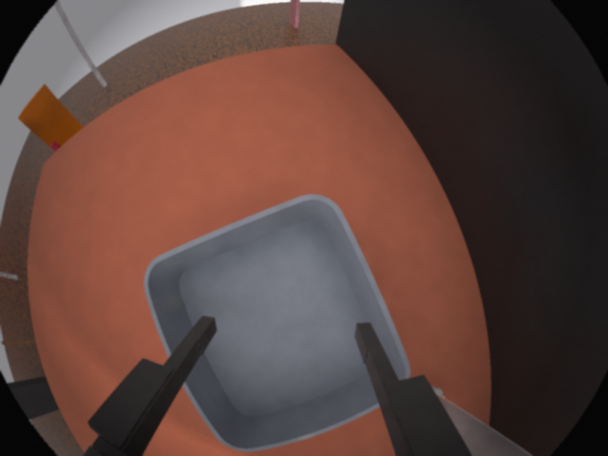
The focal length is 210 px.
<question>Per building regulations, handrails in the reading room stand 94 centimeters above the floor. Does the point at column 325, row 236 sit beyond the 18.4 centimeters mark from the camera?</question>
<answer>Yep.</answer>
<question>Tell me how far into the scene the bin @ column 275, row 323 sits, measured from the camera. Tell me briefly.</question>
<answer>Somewhere near 25.7 centimeters.</answer>
